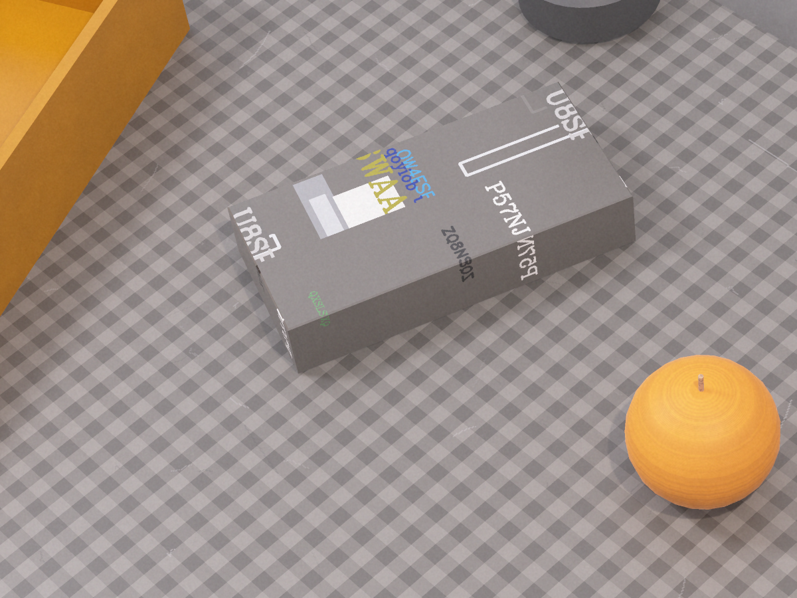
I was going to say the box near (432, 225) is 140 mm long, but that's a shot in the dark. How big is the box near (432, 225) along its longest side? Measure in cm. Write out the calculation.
Depth ≈ 119.3 cm
Endpoints: (259, 291), (606, 155)
Size in pixels = √((606 − 259)² + (291 − 155)²) = 373 px
Focal length ≈ 2330 px
Real size = depth × size in pixels / focal length = 119.3 × 373 / 2330 = 19.1 cm
